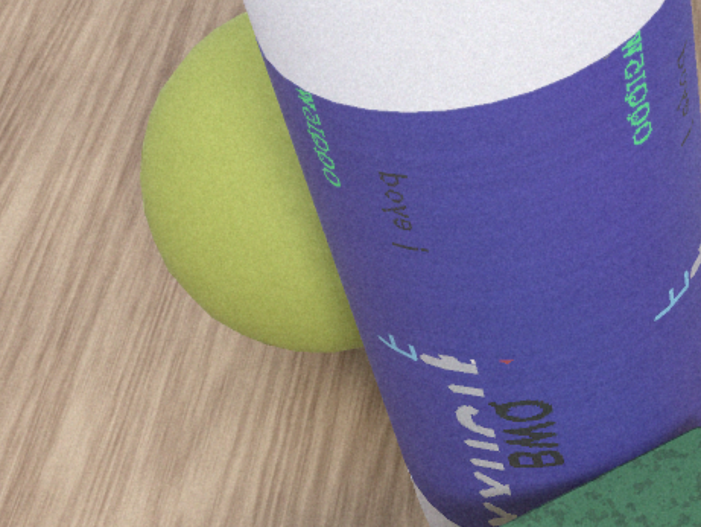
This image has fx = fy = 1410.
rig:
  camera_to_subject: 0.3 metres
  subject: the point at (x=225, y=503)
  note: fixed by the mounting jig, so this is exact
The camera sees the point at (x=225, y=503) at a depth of 0.3 metres.
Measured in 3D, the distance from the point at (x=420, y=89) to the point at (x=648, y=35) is 0.03 metres.
